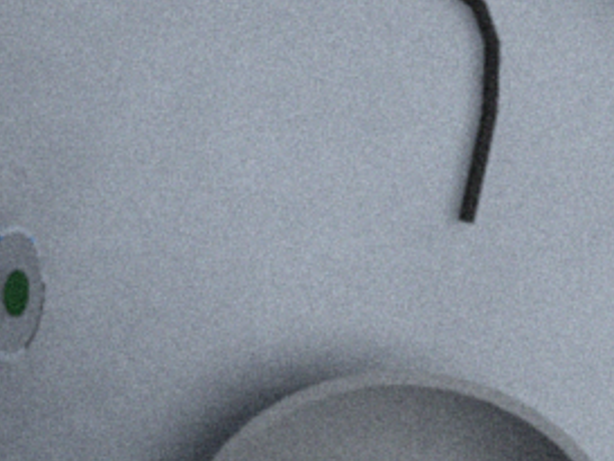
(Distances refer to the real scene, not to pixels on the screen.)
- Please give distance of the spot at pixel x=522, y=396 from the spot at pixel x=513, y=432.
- 20 mm
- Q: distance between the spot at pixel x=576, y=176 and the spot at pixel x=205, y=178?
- 89 mm
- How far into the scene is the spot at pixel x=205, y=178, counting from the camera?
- 205 mm
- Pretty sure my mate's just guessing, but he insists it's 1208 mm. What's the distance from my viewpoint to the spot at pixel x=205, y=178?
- 205 mm
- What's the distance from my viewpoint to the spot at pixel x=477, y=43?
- 194 mm
